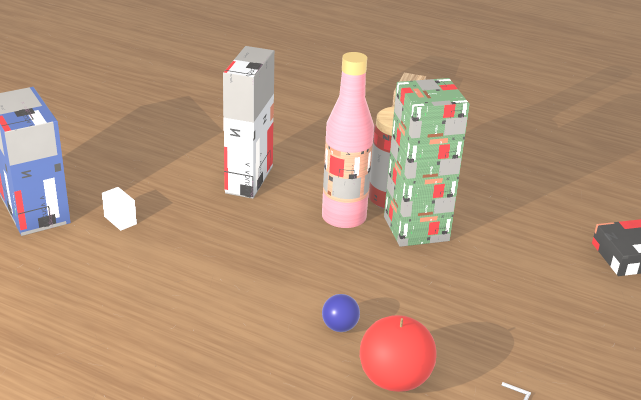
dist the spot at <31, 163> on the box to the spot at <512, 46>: 95.5 centimeters.
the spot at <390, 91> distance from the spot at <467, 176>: 27.5 centimeters.
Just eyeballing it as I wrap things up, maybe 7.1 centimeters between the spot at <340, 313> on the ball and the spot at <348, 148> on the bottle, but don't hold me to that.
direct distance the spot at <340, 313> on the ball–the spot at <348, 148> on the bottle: 23 centimeters.
